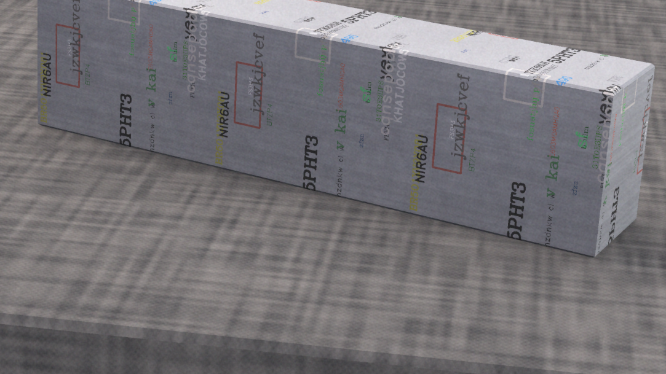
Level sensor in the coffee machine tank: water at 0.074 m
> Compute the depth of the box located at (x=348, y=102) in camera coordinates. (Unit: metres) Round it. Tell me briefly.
That's 0.5 m.
